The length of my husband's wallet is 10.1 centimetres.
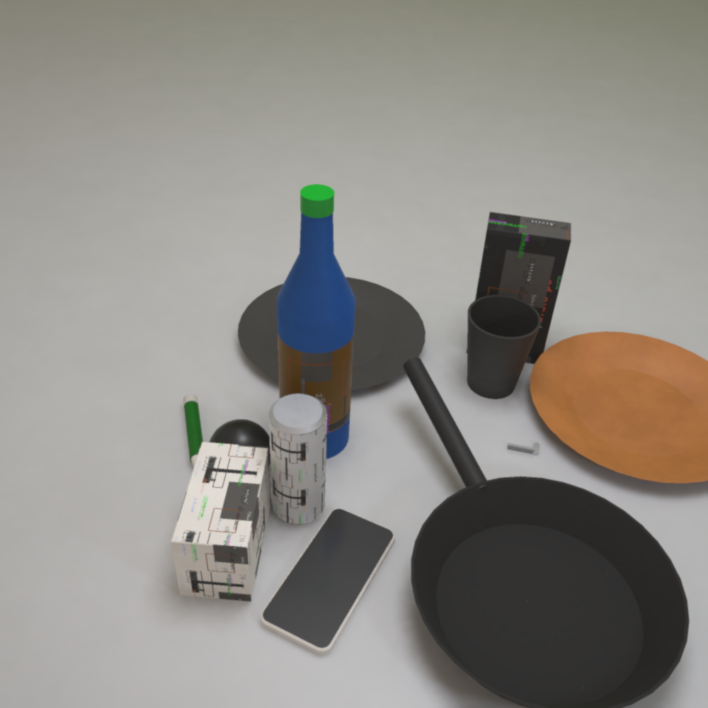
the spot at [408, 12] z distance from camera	210.8 centimetres.
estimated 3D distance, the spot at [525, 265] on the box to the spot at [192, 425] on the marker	41.6 centimetres.
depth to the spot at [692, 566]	76.6 centimetres.
